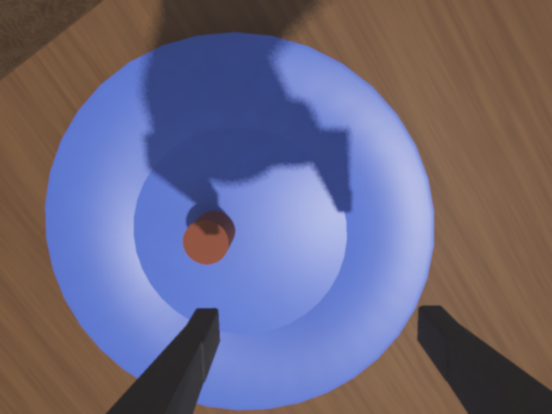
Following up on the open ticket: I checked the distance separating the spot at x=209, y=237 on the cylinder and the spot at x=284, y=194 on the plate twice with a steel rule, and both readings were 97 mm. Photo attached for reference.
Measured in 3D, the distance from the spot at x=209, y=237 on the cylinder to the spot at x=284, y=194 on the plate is 97 mm.
